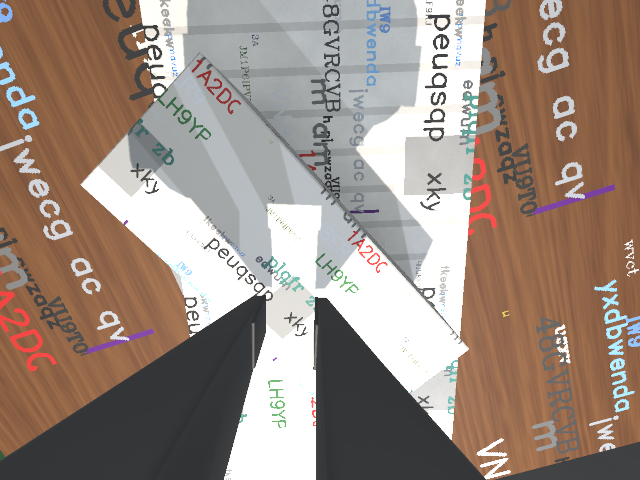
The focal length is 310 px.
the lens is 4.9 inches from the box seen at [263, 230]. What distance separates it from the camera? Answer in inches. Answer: 4.9
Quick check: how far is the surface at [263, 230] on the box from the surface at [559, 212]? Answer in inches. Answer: 8
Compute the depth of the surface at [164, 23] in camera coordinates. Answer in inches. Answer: 7
